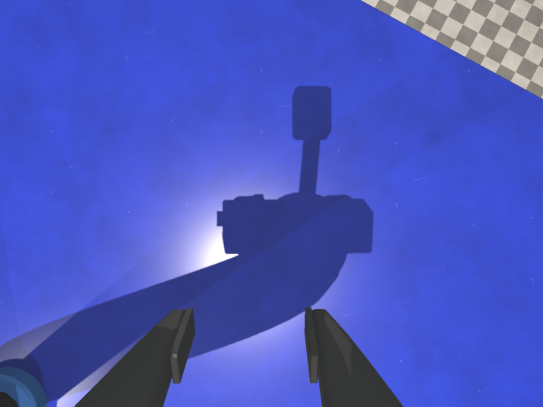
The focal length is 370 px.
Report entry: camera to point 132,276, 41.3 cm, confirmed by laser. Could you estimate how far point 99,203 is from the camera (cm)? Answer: around 41.5 cm
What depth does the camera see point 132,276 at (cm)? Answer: 41.3 cm
